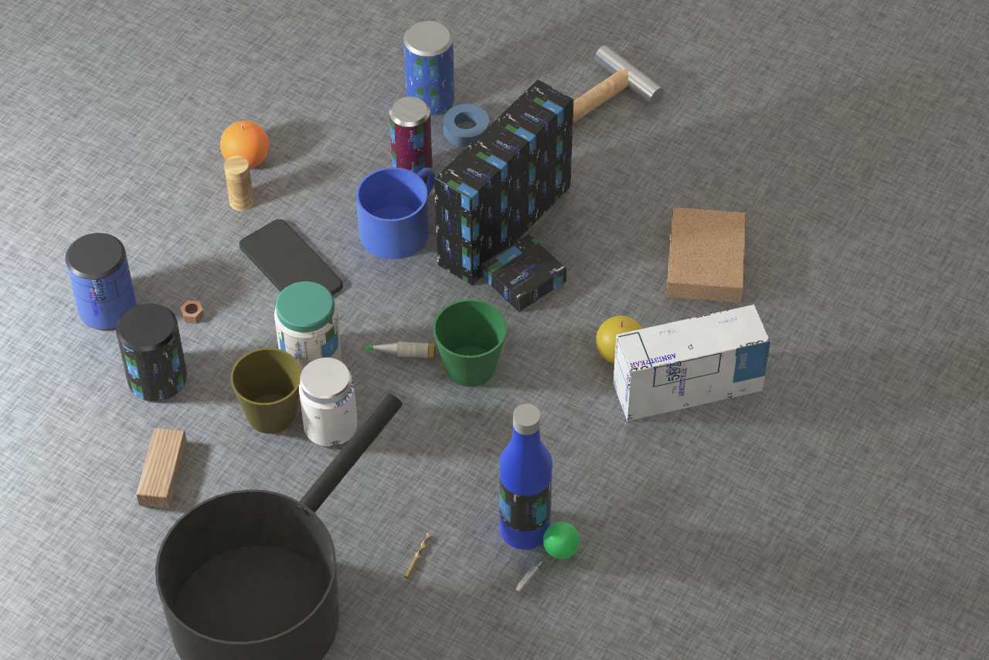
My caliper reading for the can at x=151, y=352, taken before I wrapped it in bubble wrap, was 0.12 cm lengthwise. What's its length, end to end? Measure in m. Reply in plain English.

It looks closer to 0.12 meters, so I'd double-check that 0.12 cm.

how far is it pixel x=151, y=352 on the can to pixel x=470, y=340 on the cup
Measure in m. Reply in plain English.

I get 0.4 meters.

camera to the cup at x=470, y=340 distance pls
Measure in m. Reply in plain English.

Somewhere near 2.75 meters.

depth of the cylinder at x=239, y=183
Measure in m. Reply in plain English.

It's about 2.86 meters away.

